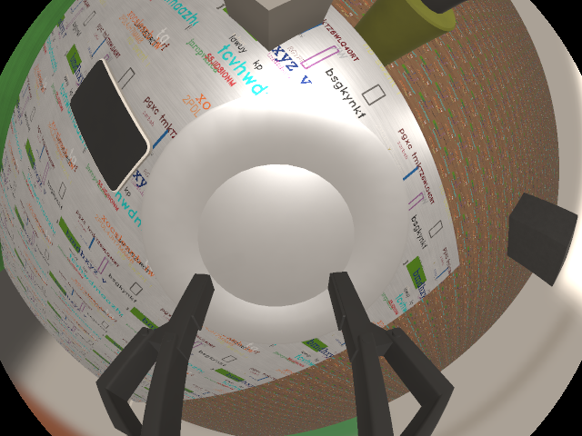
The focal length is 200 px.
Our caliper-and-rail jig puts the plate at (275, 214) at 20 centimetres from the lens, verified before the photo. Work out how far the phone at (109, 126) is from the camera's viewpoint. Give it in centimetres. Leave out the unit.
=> 14.2
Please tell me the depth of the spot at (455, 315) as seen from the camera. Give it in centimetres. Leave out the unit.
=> 176.8
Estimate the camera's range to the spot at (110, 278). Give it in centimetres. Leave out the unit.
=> 21.2
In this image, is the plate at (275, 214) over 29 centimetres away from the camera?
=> no
